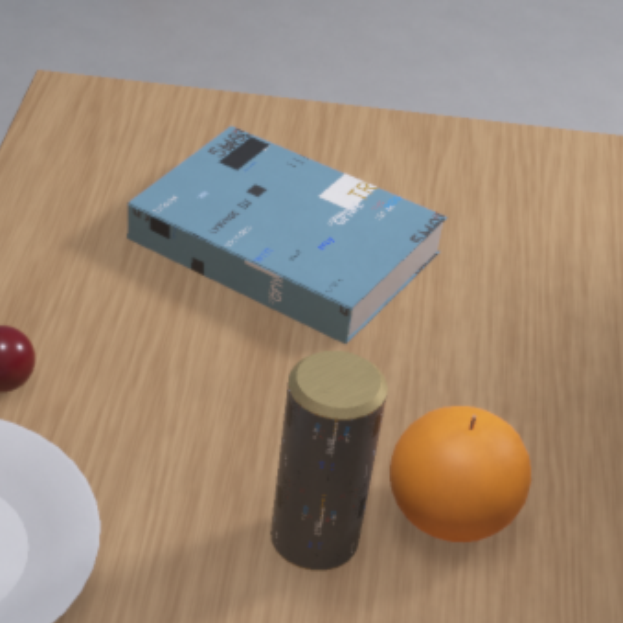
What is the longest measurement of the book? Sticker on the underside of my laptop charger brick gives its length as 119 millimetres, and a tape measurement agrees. 197 millimetres.
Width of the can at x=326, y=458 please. 51 millimetres.
